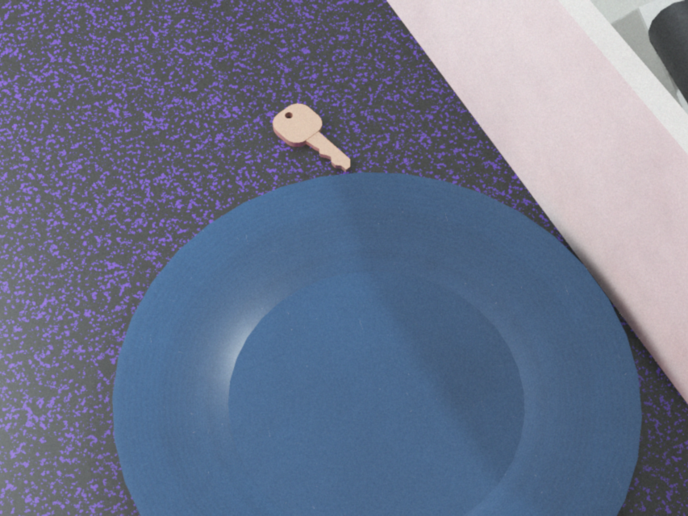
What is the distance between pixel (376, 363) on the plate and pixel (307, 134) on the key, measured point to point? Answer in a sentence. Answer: As the crow flies, pixel (376, 363) on the plate to pixel (307, 134) on the key is 12.5 cm.
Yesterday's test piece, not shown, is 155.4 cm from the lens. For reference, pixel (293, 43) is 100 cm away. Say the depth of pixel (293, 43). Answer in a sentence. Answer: Measured from the camera, pixel (293, 43) is 100 cm away.
